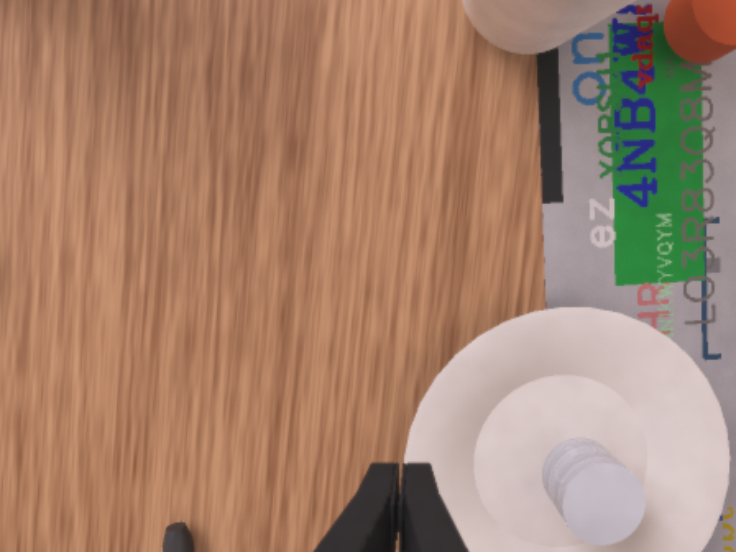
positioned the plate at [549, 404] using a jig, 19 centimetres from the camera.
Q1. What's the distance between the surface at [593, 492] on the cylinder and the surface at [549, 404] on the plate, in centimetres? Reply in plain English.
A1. Straight line: 3.2 centimetres.

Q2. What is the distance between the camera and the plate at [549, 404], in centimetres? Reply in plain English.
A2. From what you told me, 19 centimetres.

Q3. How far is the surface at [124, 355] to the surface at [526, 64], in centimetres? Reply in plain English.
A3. It comes to 15.9 centimetres.

